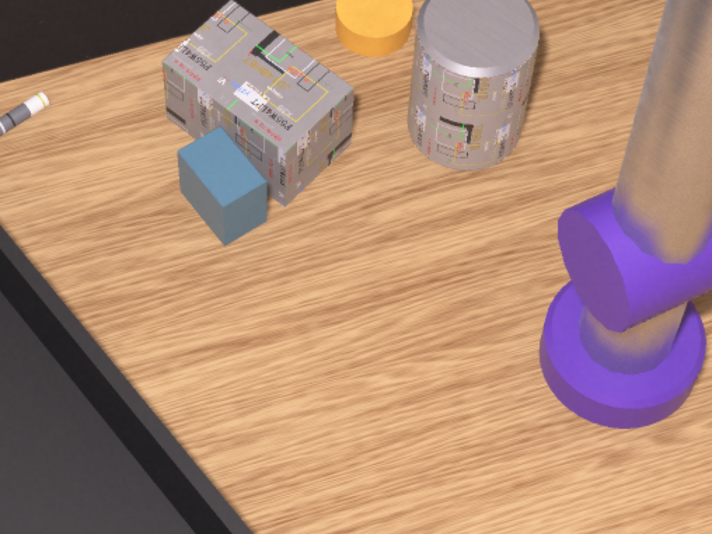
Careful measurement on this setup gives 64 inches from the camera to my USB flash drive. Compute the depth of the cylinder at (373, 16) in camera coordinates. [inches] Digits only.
51.6
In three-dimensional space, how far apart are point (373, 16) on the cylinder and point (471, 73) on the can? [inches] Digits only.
5.8
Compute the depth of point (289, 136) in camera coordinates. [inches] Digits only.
47.7
